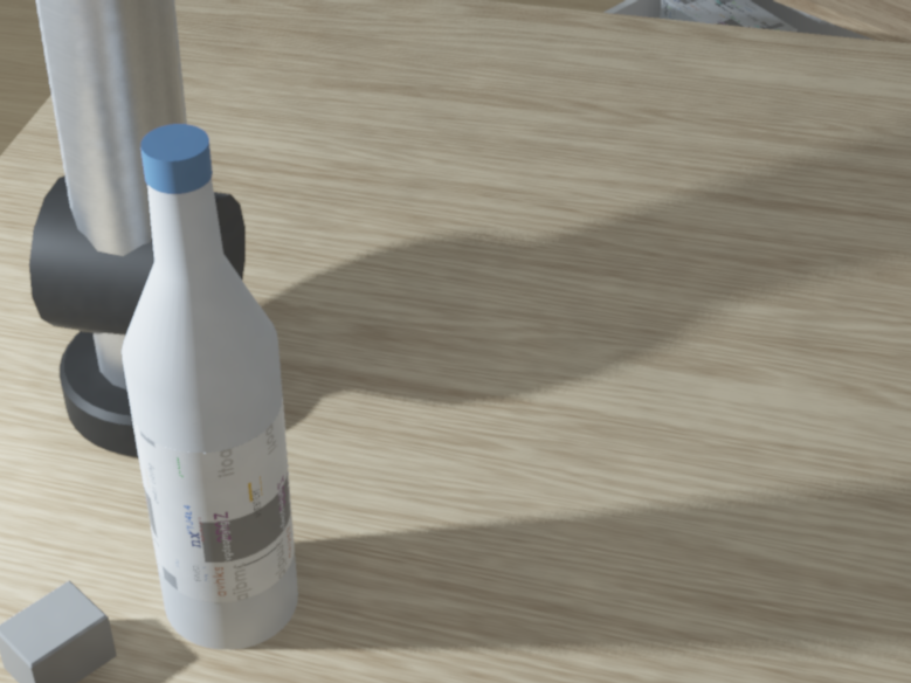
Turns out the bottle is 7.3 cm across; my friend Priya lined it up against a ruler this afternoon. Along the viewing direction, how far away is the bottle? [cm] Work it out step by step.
Physical size ≈ 7.3 cm (as stated)
Edge pixels: (129, 393), (279, 380)
Apparent size = √((279 - 129)² + (393 - 380)²) = 151 px
Focal length ≈ 1530 px
Distance from the camera = focal length × physical size / apparent size = 1530 × 7.3 / 151 = 74.0 cm
